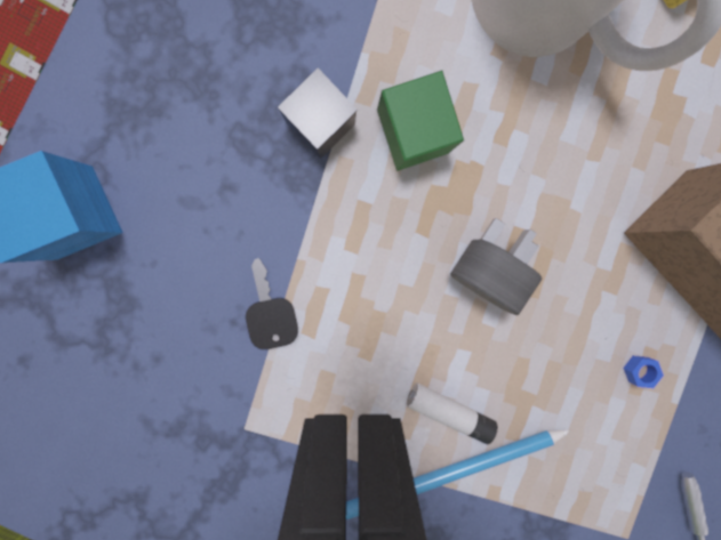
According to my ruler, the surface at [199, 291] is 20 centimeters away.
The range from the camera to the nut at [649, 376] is 20.8 centimeters.
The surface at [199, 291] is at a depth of 20 centimeters.
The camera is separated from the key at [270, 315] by 19.9 centimeters.
